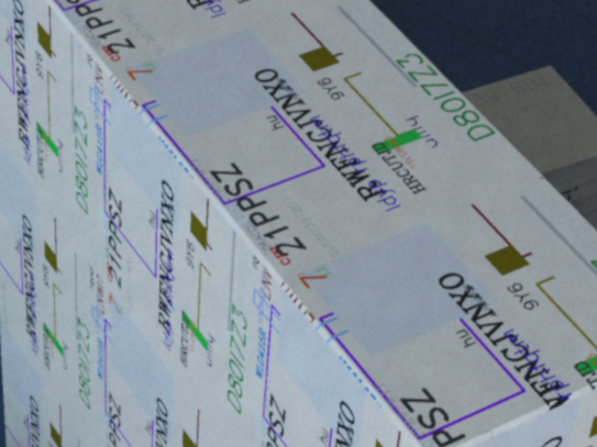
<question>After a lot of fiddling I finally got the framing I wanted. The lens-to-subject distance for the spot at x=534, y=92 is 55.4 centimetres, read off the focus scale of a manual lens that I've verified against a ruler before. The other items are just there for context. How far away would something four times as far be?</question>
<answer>That would be 221.6 centimetres.</answer>
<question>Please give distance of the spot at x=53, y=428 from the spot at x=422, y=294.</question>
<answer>I get 14.3 centimetres.</answer>
